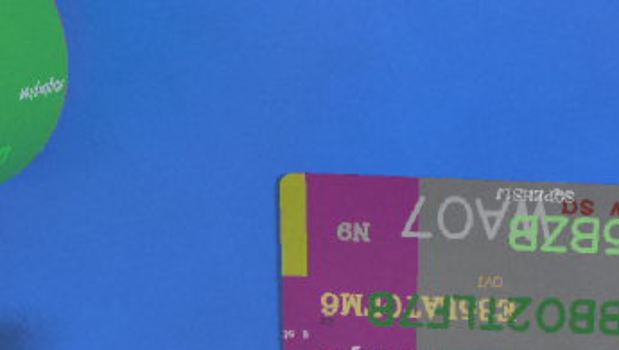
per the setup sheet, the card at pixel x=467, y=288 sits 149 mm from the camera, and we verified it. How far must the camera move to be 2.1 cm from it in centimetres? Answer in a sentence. That would be 12.8 cm.
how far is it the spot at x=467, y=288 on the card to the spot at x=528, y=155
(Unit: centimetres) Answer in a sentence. I get 2.6 cm.
